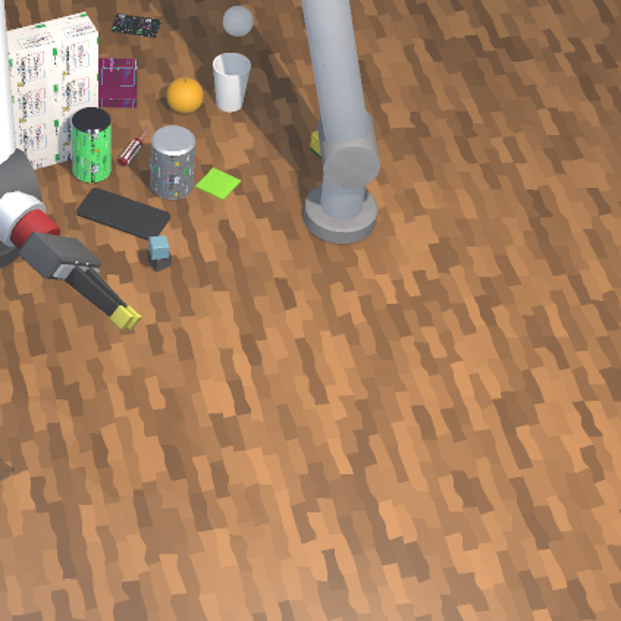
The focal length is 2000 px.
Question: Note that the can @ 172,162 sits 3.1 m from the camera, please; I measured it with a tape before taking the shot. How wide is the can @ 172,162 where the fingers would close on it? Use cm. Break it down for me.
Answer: Depth ≈ 310.0 cm (from the question)
Edges: (152, 161), (193, 163)
Size in the image = √((193 − 152)² + (163 − 161)²) = 41 px
True size = depth × size in the image ÷ focal length = 310.0 × 41 ÷ 2000 = 6.4 cm
